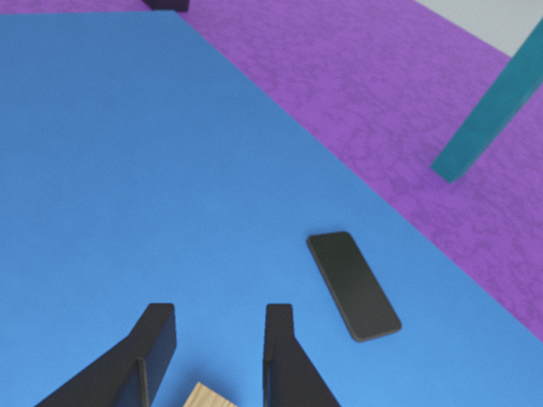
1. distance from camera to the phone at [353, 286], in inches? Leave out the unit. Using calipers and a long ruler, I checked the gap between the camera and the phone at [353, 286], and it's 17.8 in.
17.8
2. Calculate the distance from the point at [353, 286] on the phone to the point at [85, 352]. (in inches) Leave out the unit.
11.1
